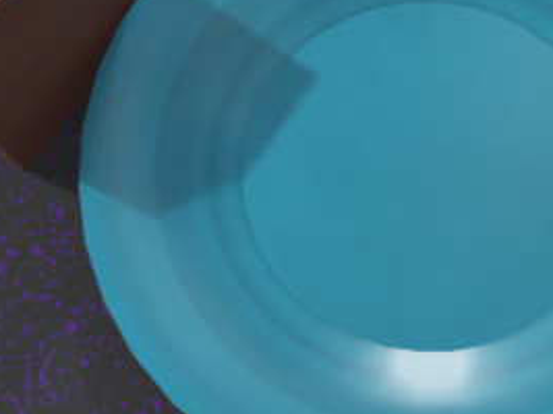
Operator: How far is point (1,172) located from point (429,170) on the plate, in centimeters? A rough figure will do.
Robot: ~12 cm.
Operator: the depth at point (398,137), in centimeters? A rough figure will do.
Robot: ~26 cm.
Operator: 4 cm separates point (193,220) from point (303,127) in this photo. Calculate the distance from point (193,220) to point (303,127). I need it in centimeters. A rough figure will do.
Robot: 4 cm.
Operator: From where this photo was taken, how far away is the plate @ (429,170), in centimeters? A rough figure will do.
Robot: ~25 cm.
